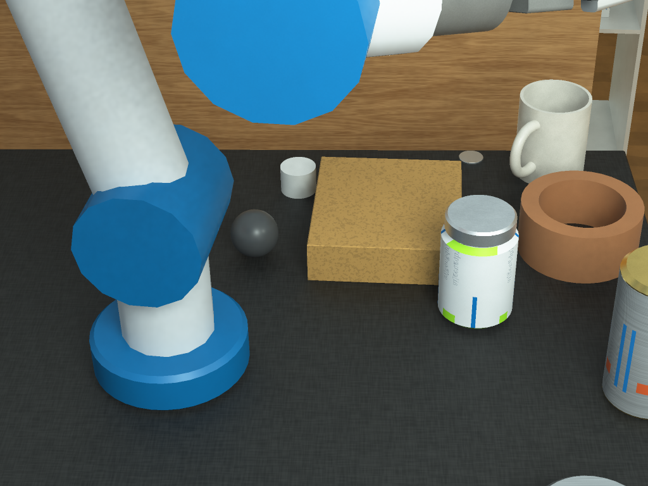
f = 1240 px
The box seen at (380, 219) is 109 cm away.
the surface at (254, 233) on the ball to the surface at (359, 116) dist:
47.7 cm
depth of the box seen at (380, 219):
109 cm
